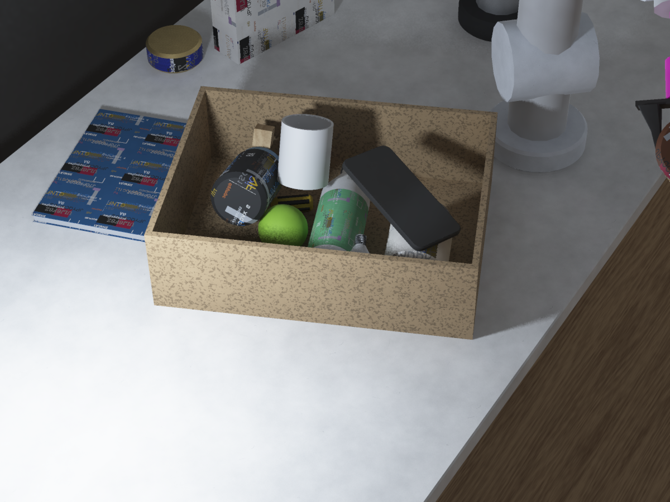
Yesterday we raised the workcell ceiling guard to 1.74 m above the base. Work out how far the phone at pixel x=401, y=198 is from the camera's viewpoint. 1.75 m
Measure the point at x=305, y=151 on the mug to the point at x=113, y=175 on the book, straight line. 0.31 m
